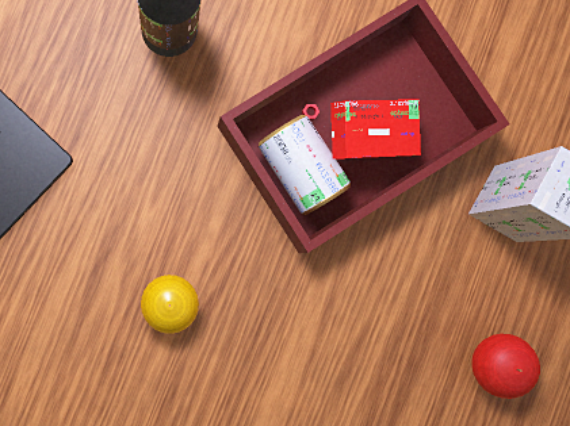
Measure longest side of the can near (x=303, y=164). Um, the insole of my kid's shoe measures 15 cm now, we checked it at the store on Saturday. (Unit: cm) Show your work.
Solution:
Depth ~ 102.6 cm
Endpoints: (280, 127), (327, 201)
Span in the image = sqrt((327 - 280)**2 + (201 - 127)**2) = 88 px
Focal length ~ 830 px
Real span = depth * span in the image / focal length = 102.6 * 88 / 830 = 10.9 cm
